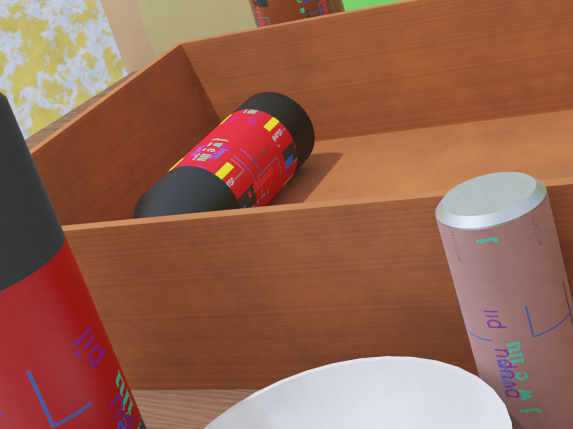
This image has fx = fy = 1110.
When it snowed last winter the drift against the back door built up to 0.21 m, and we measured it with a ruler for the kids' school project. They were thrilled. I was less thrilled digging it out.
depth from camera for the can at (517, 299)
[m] Roughly 0.514 m from the viewpoint.
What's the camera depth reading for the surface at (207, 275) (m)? The surface at (207, 275) sits about 0.661 m away.
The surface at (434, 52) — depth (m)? Close to 0.965 m.
